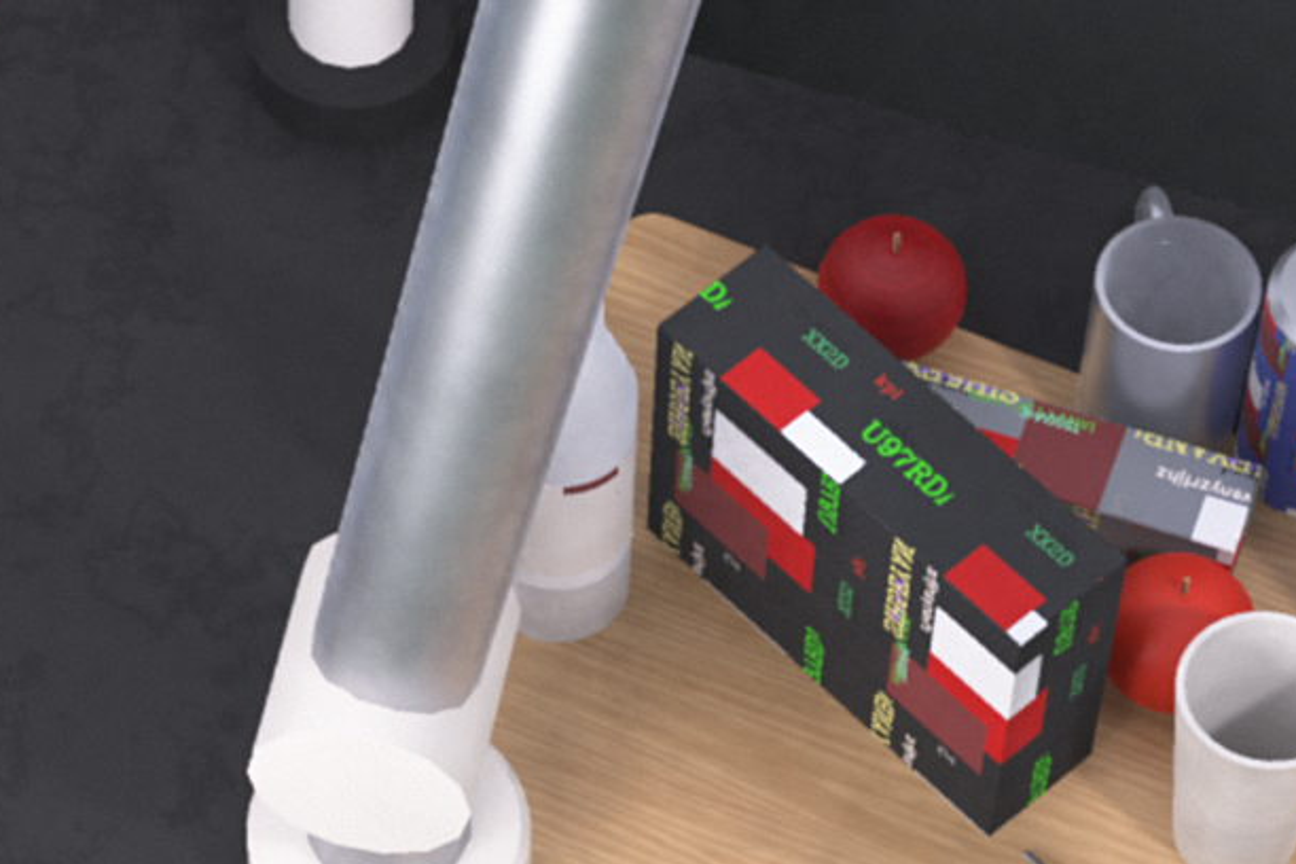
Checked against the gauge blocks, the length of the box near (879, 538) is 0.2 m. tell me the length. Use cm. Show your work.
Real size ≈ 20.0 cm (from the question)
There's nothing to calculate: the length is 20.0 cm.
